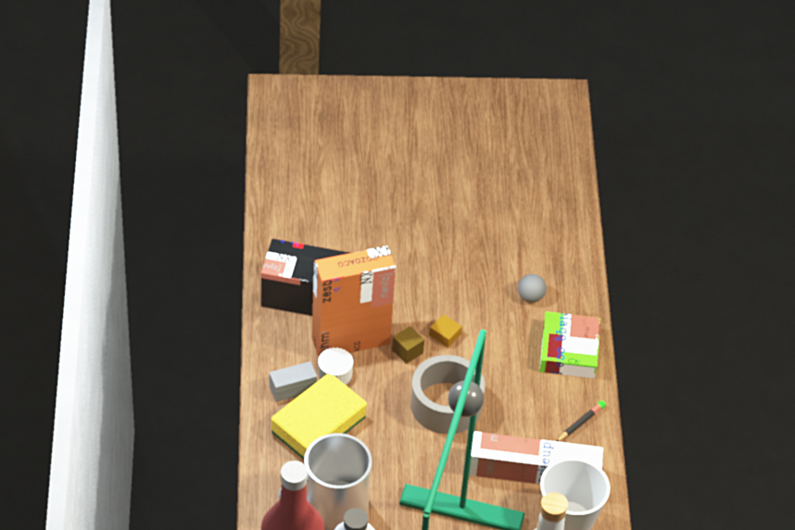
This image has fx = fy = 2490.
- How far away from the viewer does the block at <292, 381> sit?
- 3.31 m
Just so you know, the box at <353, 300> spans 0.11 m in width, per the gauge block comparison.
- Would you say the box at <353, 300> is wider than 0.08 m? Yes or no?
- yes
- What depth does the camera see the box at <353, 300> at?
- 3.32 m
